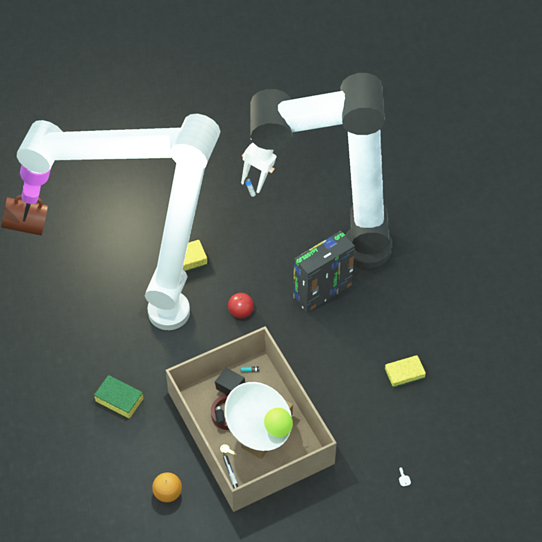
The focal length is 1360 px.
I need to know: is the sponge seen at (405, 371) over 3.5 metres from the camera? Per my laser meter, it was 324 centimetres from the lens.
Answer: No
